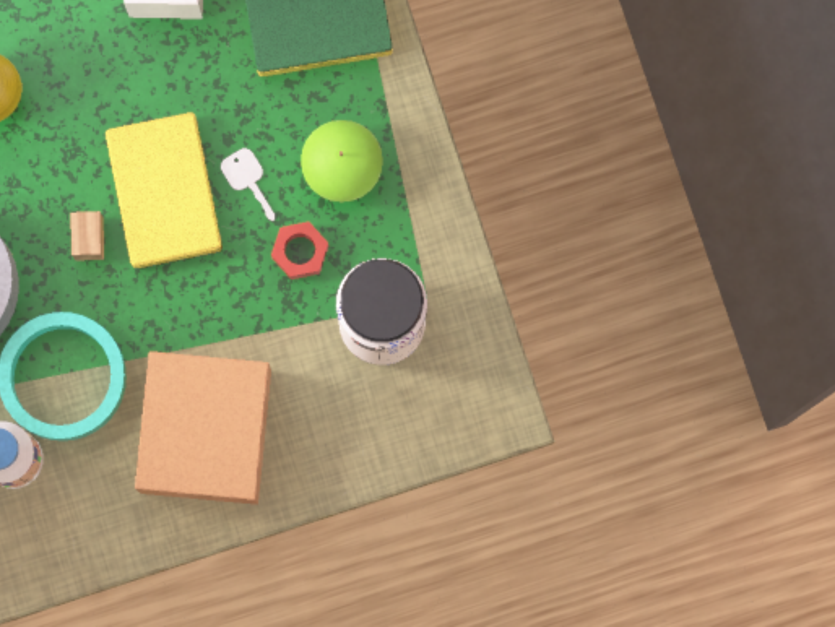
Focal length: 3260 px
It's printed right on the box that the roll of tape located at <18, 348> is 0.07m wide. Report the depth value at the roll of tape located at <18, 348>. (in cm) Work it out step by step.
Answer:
Real span ≈ 7.0 cm (given)
Edges: (17, 421), (107, 332)
Span in pixels = √((107 - 17)² + (421 - 332)²) = 127 px
Distance = focal length × real span / span in pixels = 3260 × 7.0 / 127 = 179.7 cm
